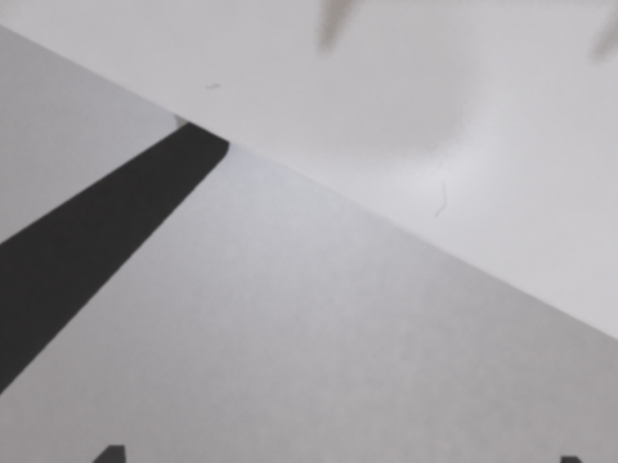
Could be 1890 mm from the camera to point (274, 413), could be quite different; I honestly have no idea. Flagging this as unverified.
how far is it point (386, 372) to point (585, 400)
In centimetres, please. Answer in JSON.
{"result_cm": 40.4}

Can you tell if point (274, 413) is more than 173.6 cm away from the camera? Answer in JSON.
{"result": false}

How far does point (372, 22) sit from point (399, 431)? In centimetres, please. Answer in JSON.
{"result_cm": 125.9}

